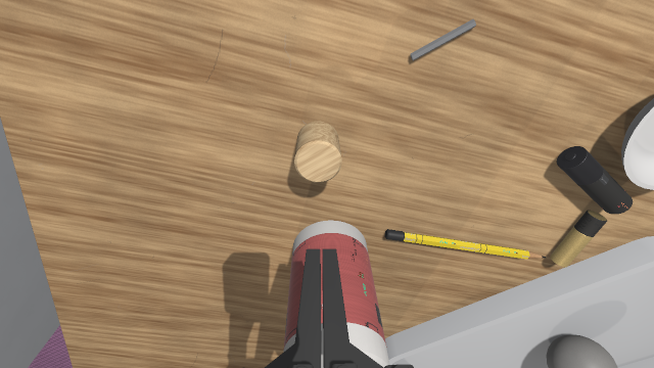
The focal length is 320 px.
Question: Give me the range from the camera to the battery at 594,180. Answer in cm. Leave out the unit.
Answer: 21.6

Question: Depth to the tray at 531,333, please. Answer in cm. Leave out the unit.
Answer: 33.4

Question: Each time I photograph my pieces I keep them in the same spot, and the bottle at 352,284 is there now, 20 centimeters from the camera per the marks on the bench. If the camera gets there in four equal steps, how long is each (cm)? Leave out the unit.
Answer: 5

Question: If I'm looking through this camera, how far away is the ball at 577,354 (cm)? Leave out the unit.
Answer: 30.3

